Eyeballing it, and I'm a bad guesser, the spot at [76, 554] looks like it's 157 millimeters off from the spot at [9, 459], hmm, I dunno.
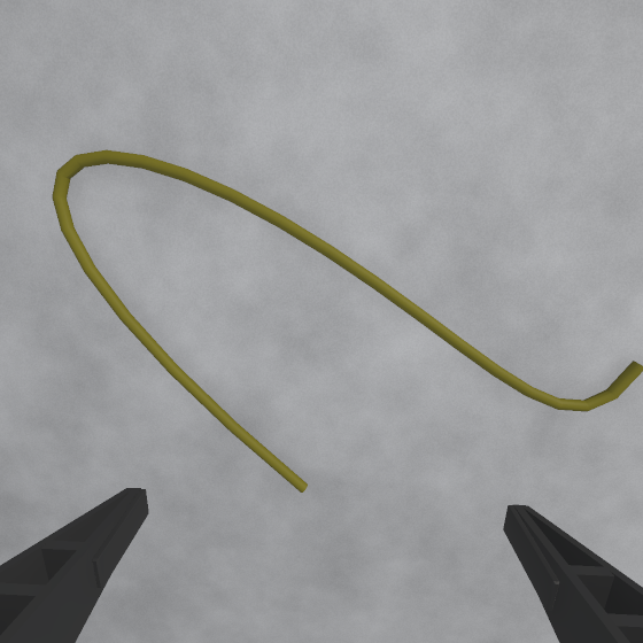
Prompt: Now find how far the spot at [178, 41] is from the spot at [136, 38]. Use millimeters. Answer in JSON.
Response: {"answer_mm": 18}

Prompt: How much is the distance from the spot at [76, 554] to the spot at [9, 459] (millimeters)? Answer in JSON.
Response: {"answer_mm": 203}

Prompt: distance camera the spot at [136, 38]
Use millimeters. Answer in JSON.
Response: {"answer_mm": 159}

